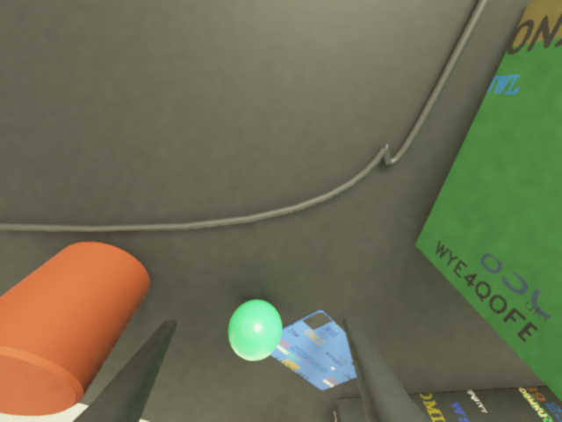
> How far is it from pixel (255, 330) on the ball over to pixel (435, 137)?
Approximately 0.118 meters.
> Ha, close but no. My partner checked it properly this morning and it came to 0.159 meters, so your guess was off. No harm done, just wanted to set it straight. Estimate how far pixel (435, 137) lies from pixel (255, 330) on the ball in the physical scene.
It's 0.159 meters.
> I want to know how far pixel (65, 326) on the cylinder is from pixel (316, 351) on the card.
Straight line: 0.192 meters.
